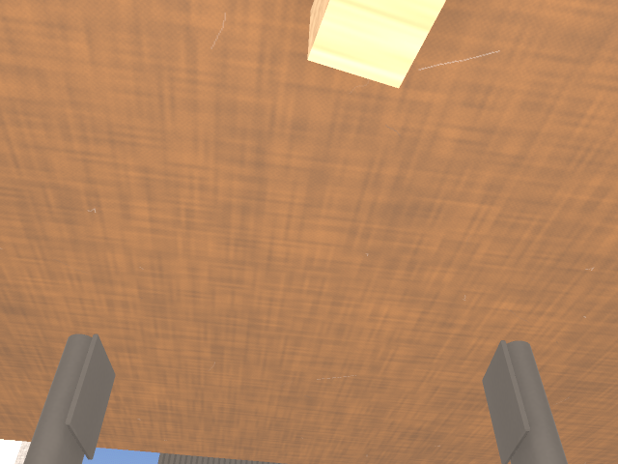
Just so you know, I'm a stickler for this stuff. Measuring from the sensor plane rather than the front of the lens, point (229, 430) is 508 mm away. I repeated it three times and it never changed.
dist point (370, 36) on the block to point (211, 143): 102 mm.
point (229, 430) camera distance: 508 mm.
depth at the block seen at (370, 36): 177 mm.
